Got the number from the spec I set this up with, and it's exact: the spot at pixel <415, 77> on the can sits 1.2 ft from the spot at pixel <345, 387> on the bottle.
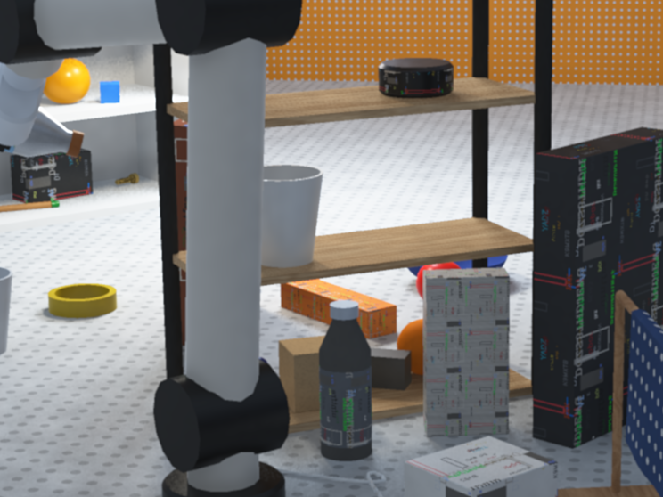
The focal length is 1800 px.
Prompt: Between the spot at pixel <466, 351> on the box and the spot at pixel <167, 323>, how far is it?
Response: roughly 1.2 ft

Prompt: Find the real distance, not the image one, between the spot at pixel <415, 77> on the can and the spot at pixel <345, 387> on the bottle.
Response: 1.2 ft

